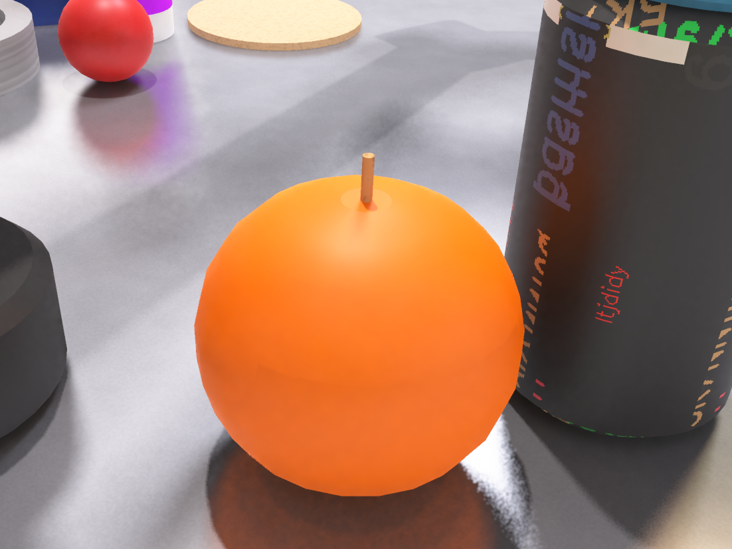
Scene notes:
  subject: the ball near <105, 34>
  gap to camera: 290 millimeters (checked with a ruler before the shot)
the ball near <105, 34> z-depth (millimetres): 290
